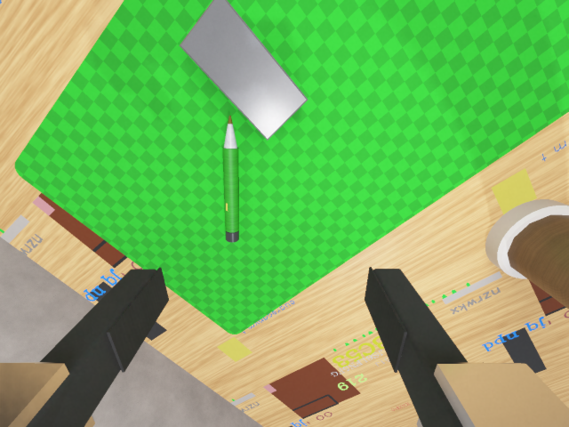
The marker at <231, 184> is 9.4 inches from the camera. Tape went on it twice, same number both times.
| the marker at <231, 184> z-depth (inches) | 9.4 |
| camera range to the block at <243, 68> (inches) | 6.7 |
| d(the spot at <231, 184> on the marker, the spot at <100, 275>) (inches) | 8.5 |
